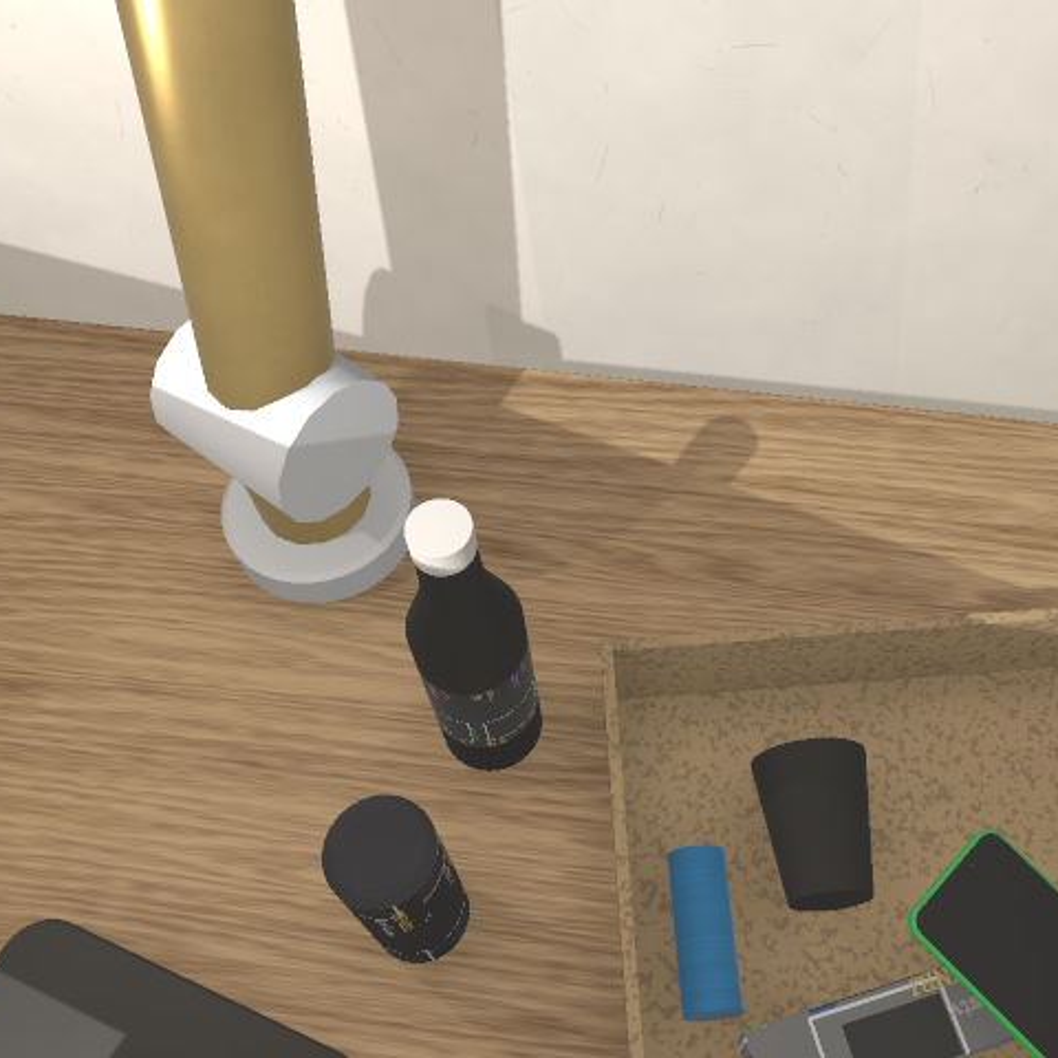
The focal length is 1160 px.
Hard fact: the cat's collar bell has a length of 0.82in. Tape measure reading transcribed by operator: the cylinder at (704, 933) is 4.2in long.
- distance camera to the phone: 28.1in
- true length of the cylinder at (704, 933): 4.2in
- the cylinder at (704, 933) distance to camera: 29.3in
